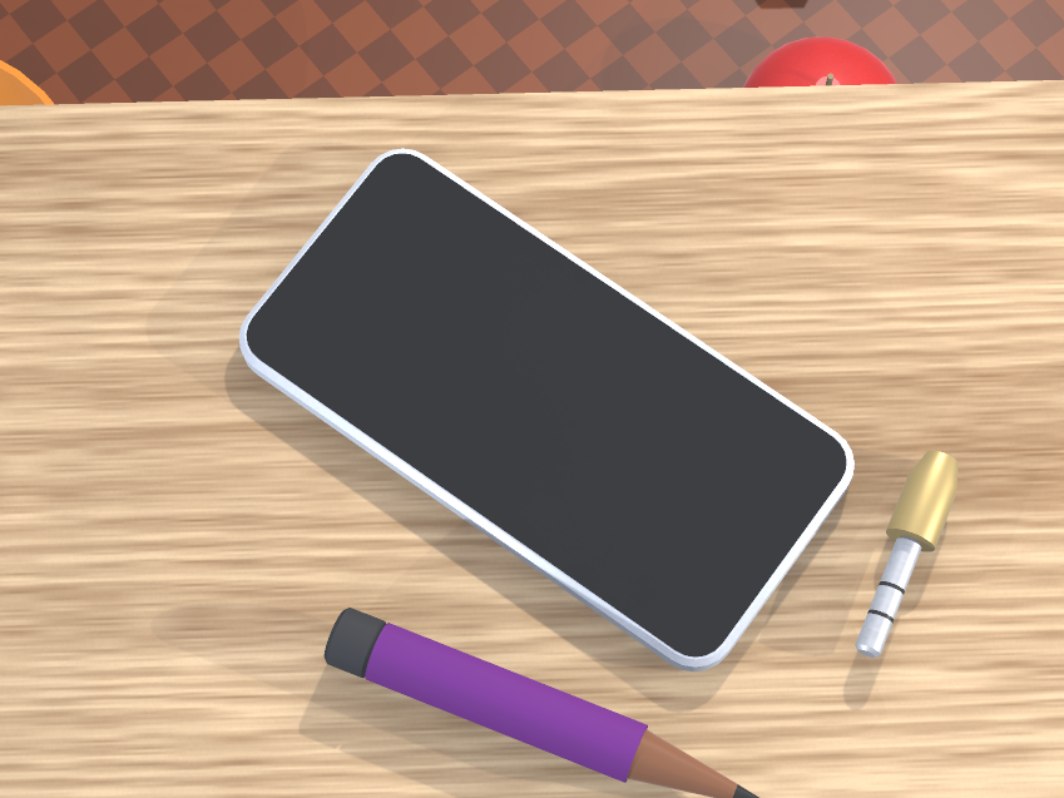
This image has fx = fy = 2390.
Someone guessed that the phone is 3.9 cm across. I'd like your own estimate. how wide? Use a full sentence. The width of the phone is 6.9 cm.
